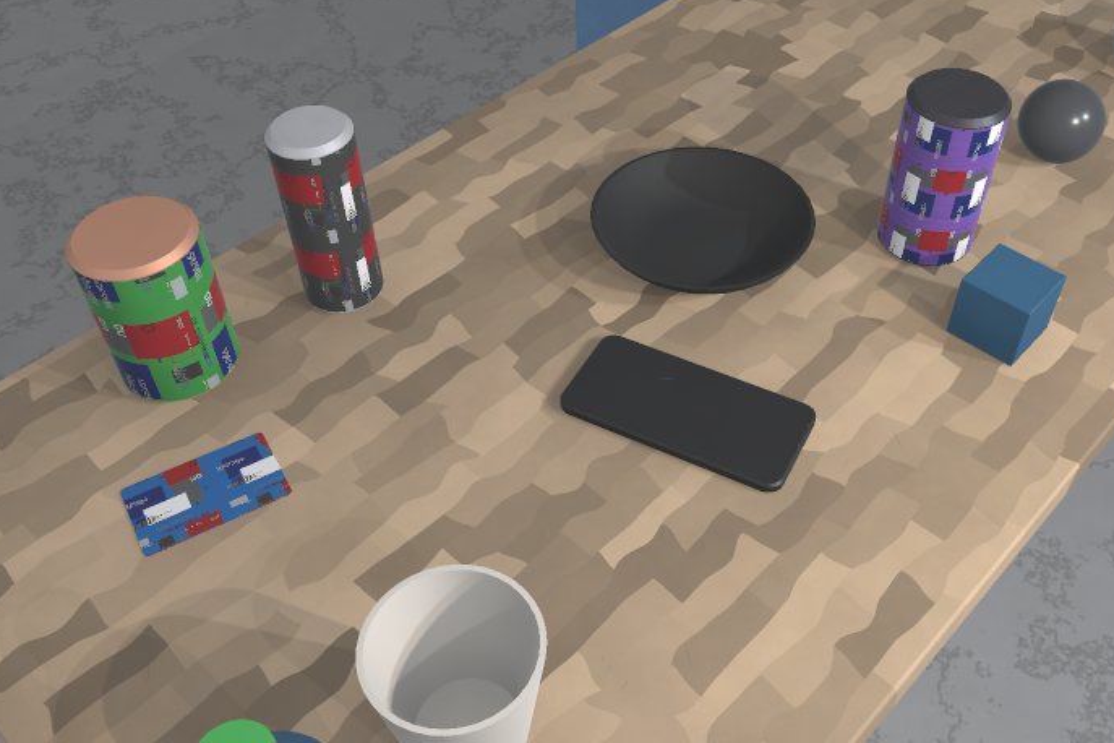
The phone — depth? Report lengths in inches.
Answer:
27.2
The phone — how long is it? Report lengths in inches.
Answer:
5.7
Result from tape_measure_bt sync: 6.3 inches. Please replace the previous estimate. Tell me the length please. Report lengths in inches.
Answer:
6.3
